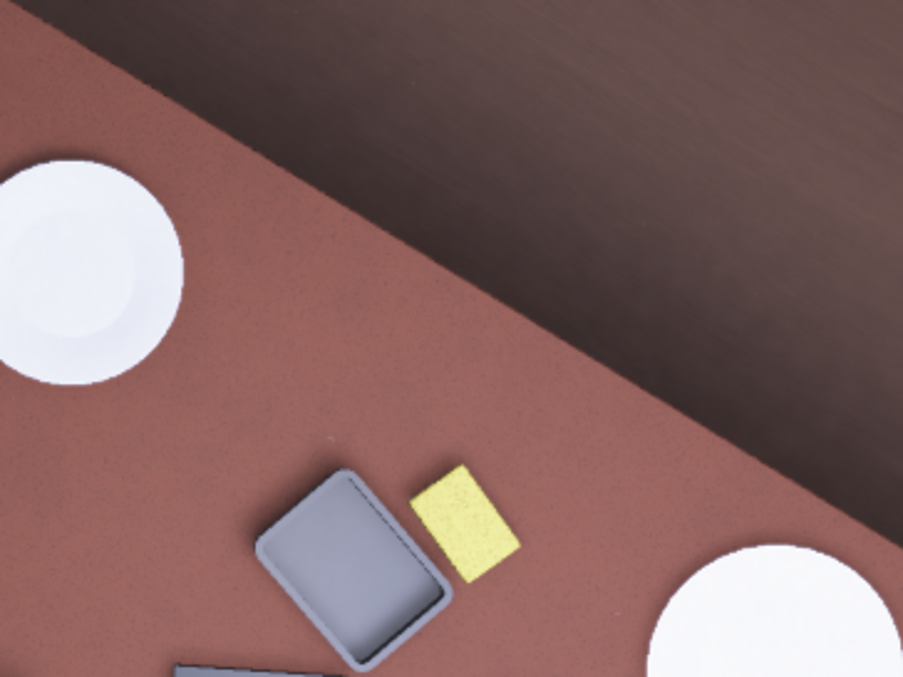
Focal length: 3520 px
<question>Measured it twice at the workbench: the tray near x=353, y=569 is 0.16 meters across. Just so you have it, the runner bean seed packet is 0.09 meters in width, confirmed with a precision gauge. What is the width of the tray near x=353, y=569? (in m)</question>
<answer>From what you told me, 0.16 meters.</answer>
